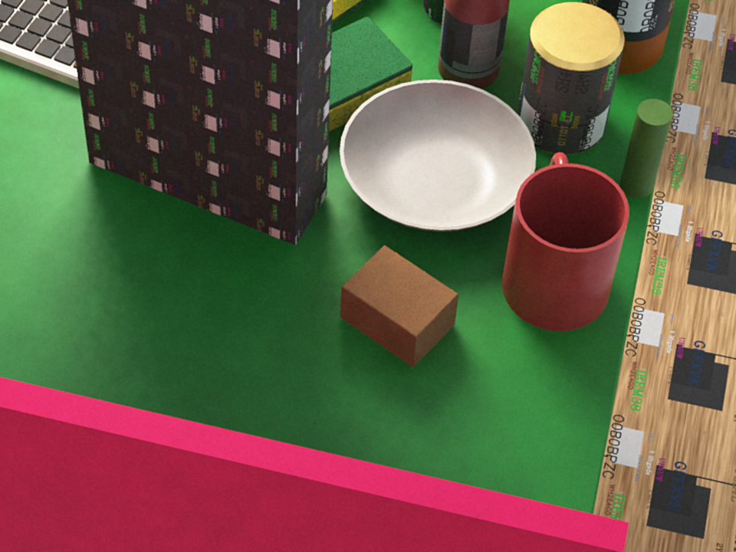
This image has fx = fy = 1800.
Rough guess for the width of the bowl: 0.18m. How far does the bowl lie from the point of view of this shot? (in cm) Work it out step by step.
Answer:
Physical size: about 15.6 cm
Edges: (340, 155), (535, 155)
Size in pixels = 535 - 340 = 195 px
Depth = focal length * physical size / size in pixels = 1800 * 15.6 / 195 = 144.0 cm
